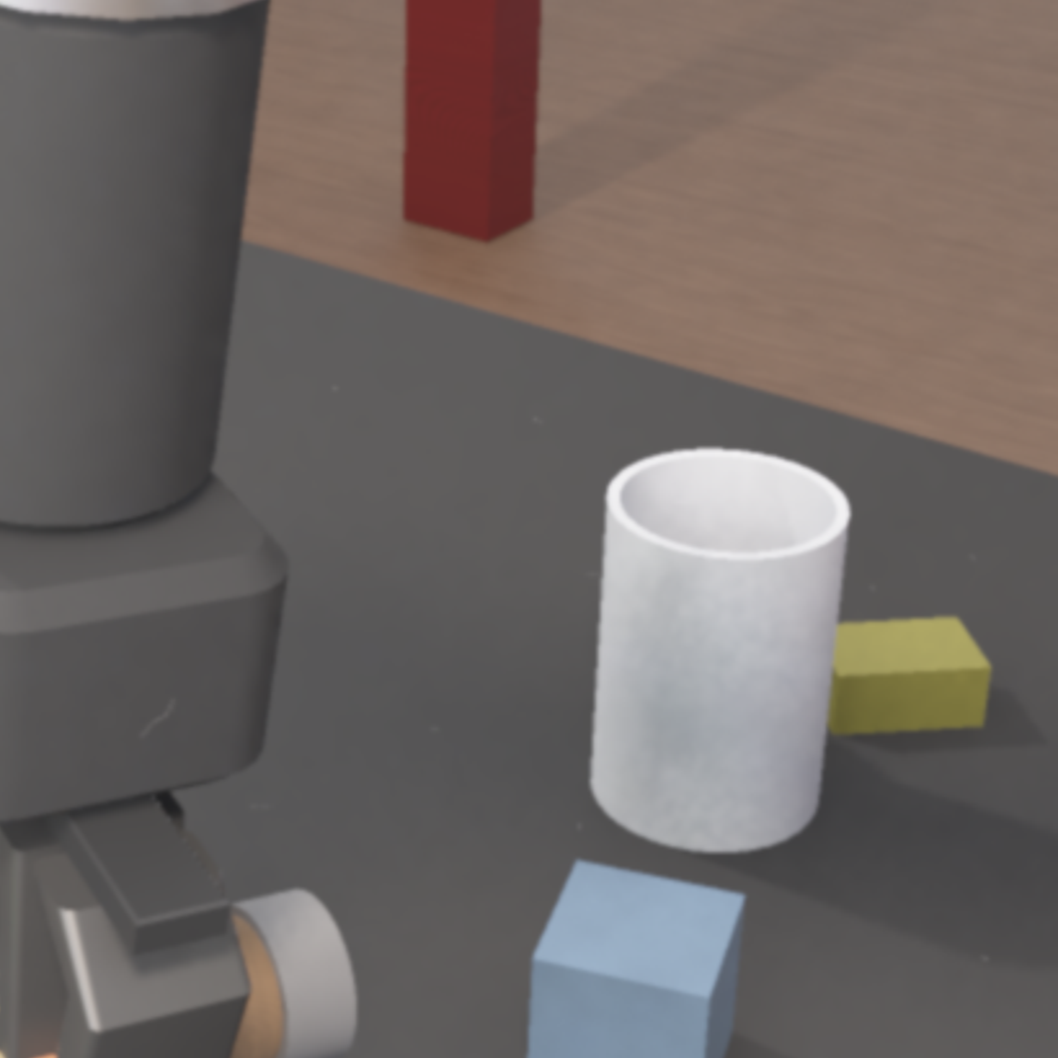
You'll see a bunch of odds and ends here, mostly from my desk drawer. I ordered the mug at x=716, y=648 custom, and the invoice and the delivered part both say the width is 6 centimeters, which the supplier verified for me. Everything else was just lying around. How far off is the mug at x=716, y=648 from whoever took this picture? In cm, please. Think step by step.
Physical size ~ 6.0 cm (your figure)
Edge pixels: (599, 644), (831, 658)
Size in the image = sqrt((831 - 599)**2 + (658 - 644)**2) = 232 px
Focal length ~ 2460 px
Depth = focal length * physical size / size in the image = 2460 * 6.0 / 232 = 63.6 cm
